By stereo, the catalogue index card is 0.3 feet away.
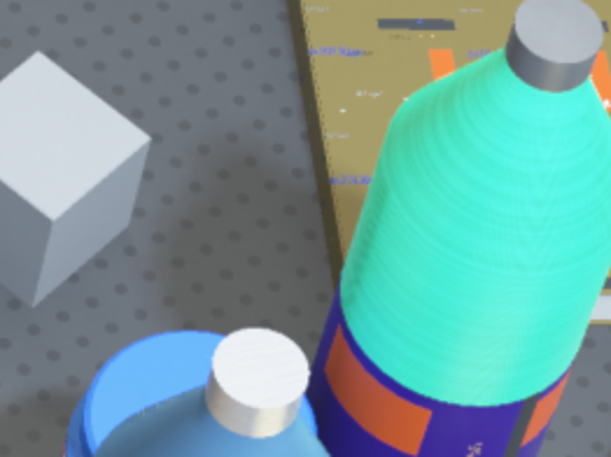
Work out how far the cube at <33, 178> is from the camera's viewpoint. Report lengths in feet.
It's about 6.4 feet away.
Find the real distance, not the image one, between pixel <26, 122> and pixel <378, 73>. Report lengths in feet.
Just about 0.5 feet.
